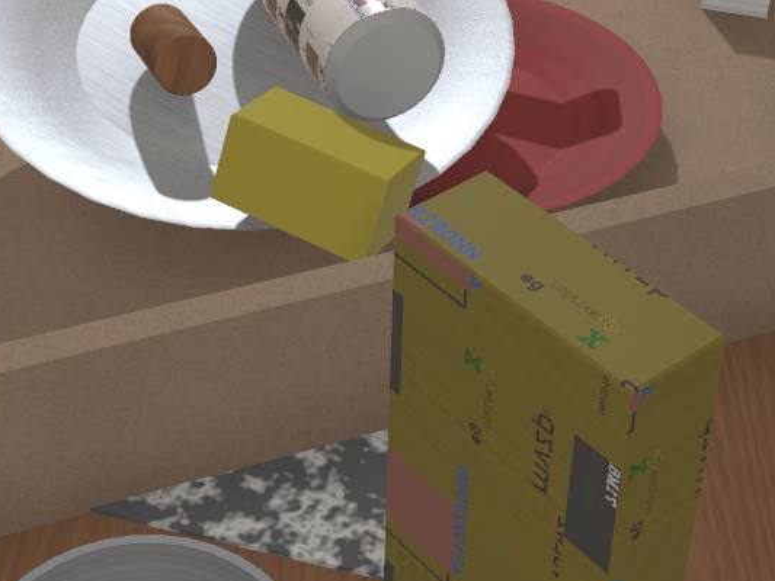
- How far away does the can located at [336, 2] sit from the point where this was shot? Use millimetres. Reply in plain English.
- Measured from the camera, the can located at [336, 2] is 724 mm away.
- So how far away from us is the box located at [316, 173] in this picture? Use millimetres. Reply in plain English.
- The distance from the camera to the box located at [316, 173] is 671 mm.
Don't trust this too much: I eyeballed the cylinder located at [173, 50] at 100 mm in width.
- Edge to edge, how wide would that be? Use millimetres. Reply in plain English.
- Measured across, the cylinder located at [173, 50] comes to 27 mm.
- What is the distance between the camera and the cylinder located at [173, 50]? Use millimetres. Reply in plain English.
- The distance from the camera to the cylinder located at [173, 50] is 748 mm.
